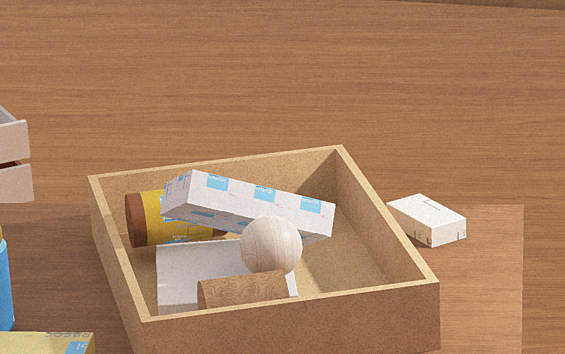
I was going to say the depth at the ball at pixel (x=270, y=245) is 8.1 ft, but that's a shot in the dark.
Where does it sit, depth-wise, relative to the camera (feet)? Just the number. 7
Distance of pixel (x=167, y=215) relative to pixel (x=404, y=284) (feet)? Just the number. 1
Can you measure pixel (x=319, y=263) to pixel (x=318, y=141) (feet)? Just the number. 8.5
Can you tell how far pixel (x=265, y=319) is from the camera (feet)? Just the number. 6.7
